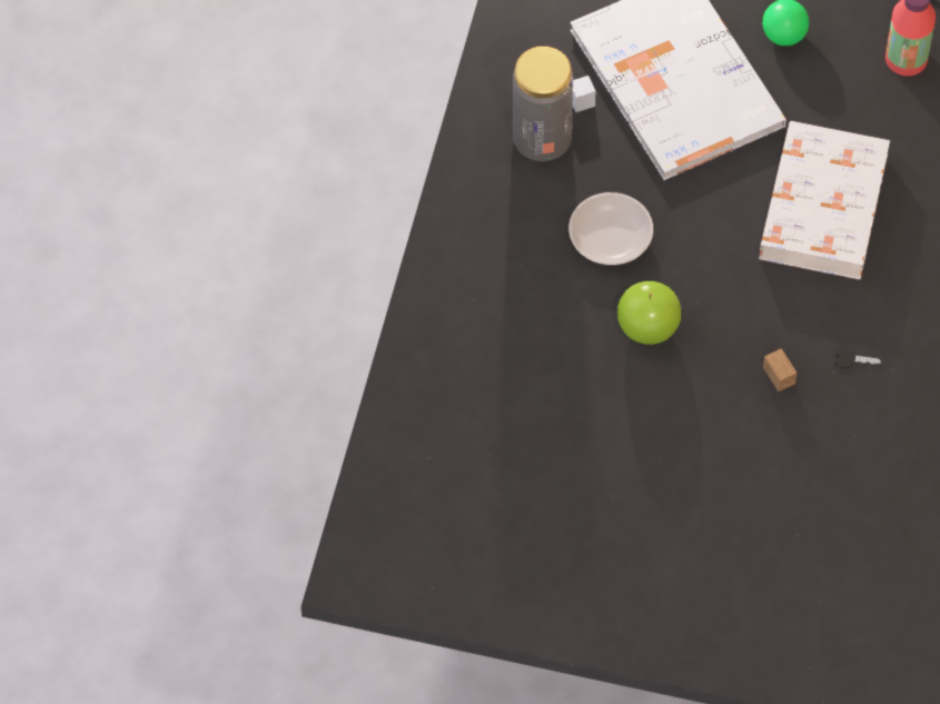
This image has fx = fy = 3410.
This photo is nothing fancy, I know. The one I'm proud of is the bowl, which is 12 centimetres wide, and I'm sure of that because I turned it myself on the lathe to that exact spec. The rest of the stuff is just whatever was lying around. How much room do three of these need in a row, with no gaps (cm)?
36 centimetres
